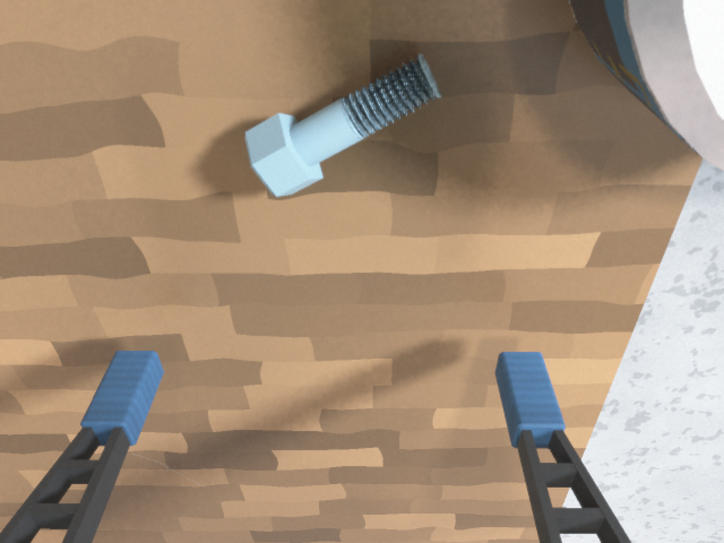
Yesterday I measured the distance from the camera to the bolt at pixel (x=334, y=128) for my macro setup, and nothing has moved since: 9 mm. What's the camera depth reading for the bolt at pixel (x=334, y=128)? It looks closer to 9 centimetres, so I'd double-check that 9 mm.
